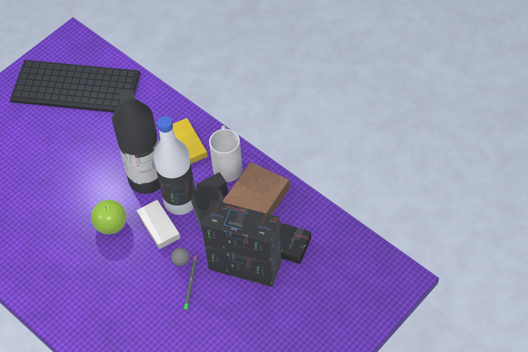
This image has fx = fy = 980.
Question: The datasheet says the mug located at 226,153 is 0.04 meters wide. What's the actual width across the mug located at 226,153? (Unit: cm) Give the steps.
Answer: Actual size = 4.0 cm (your figure)
No estimate is needed, so the answer is 4.0 cm.
